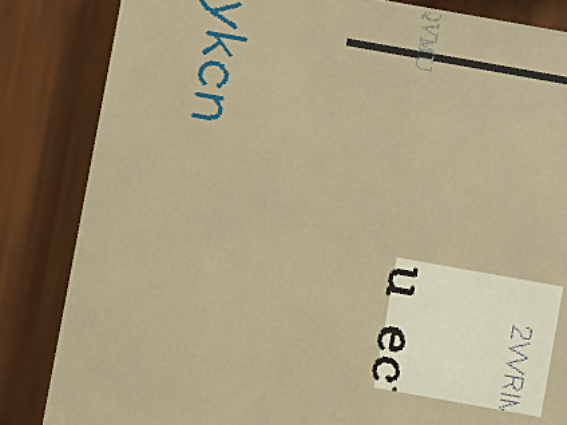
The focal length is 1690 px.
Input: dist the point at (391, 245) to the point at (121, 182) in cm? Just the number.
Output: 4.6
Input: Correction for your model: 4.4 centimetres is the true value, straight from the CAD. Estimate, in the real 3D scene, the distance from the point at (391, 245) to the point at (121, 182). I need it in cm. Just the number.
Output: 4.4
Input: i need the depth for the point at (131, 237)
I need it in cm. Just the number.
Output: 27.1
